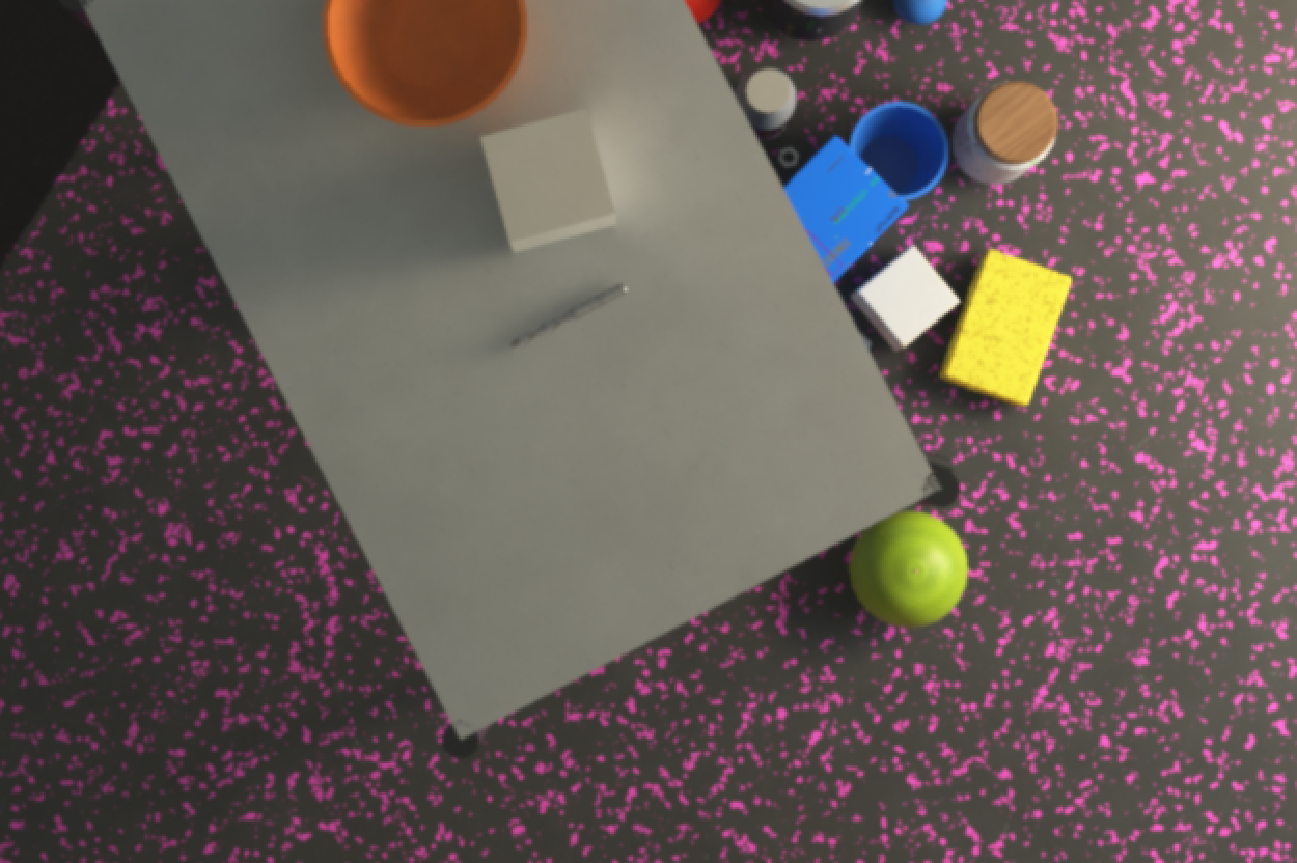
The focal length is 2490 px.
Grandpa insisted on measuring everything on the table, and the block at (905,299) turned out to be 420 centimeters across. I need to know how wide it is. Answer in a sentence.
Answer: About 5.6 centimeters, going by the photo. Is 420 centimeters a typo?
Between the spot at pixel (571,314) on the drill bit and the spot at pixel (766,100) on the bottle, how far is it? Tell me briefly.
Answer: Just about 55.5 centimeters.
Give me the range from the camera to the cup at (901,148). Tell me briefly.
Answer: Roughly 180.7 centimeters from the viewpoint.
